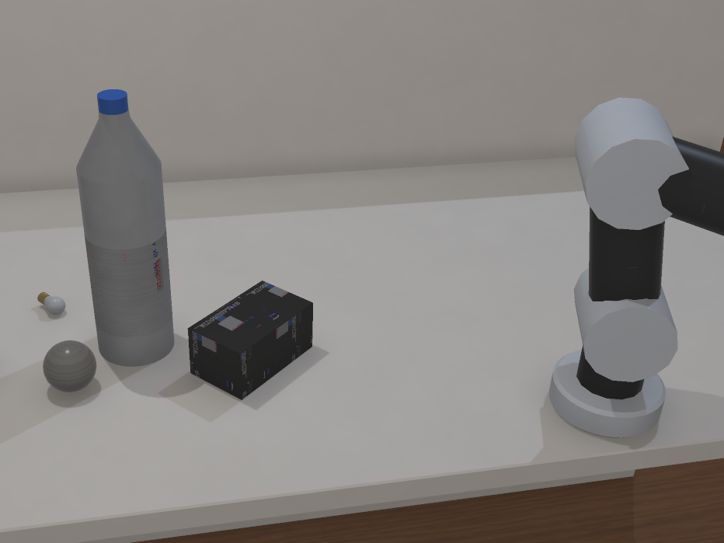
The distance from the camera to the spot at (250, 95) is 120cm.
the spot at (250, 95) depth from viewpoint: 120cm
